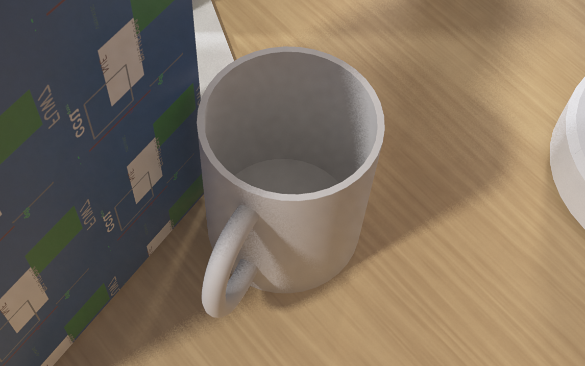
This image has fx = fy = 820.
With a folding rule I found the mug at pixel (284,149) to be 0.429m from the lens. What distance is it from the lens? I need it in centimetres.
It's 42.9cm, as stated.
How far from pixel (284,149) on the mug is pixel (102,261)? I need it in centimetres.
It comes to 11.7cm.
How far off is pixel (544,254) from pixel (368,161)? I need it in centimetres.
Straight line: 13.8cm.
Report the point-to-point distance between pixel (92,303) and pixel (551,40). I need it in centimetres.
I get 30.8cm.
